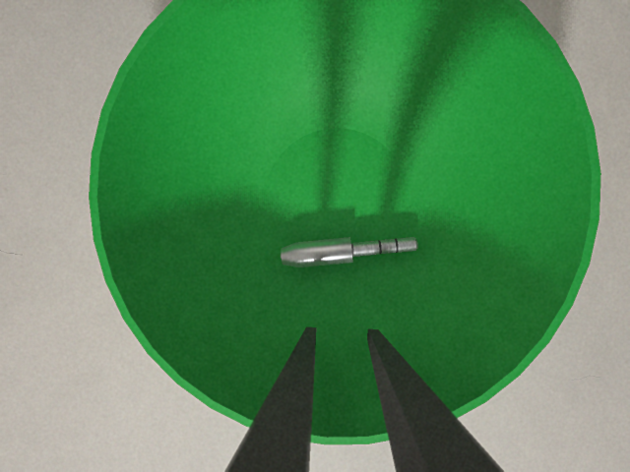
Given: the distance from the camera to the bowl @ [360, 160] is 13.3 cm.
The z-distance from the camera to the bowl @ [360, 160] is 13.3 cm.
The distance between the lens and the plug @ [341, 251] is 12.7 cm.
